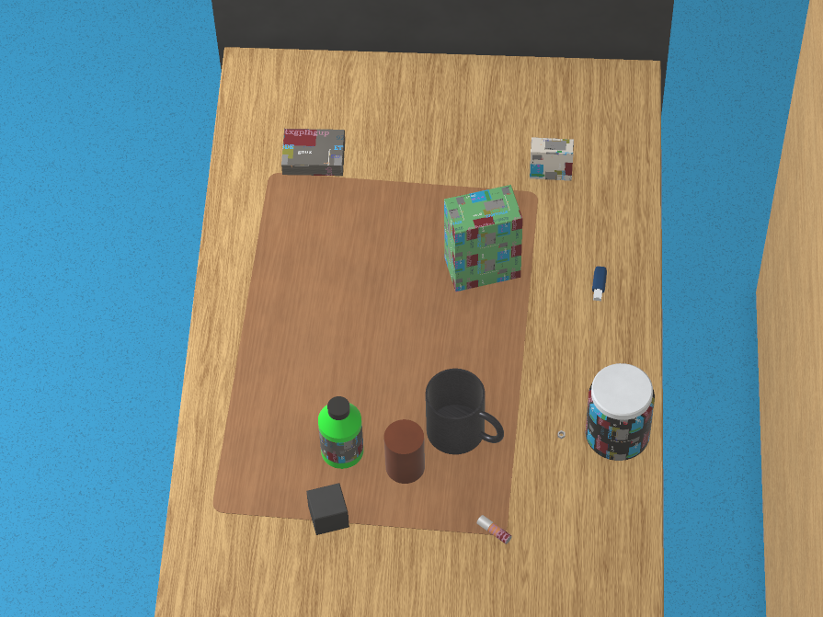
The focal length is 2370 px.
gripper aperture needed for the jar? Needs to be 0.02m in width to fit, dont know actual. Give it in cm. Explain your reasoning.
Depth ~ 319.6 cm
Edges: (587, 408), (652, 415)
Size in pixels = sqrt((652 - 587)**2 + (415 - 408)**2) = 65 px
True size = depth * size in pixels / focal length = 319.6 * 65 / 2370 = 8.8 cm
